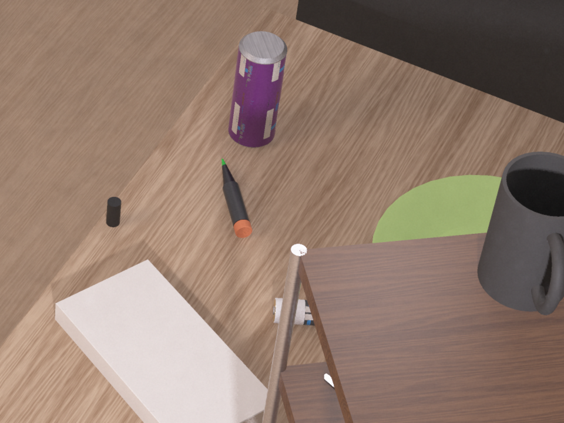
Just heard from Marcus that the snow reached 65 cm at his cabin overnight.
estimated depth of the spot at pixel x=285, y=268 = 208 cm
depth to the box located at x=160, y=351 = 194 cm
